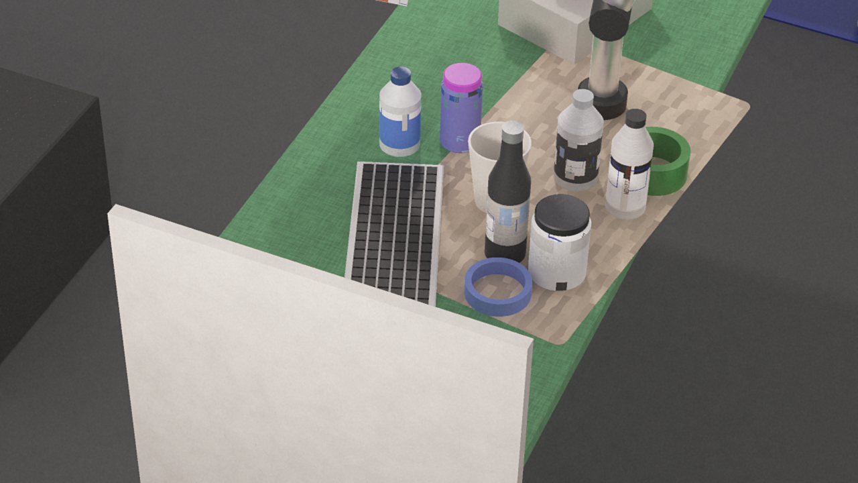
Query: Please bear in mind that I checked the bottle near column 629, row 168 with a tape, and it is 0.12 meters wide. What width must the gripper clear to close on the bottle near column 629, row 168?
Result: 0.12 meters.
